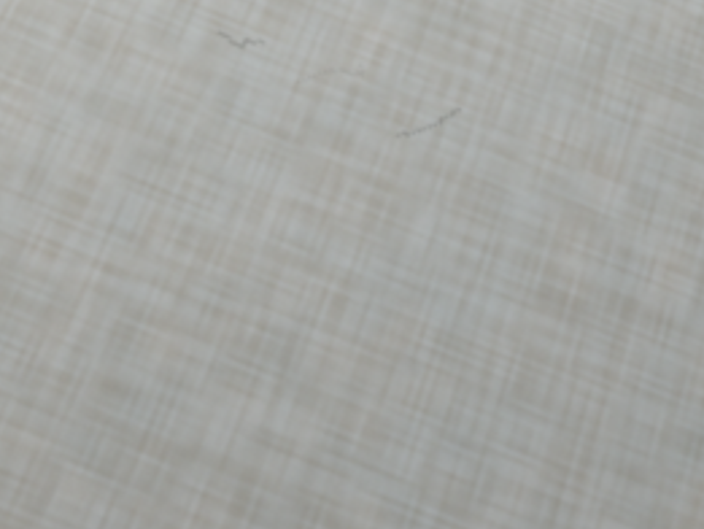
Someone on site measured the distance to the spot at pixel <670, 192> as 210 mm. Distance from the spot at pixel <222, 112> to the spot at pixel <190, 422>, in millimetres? 58 mm
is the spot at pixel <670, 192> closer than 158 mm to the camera No
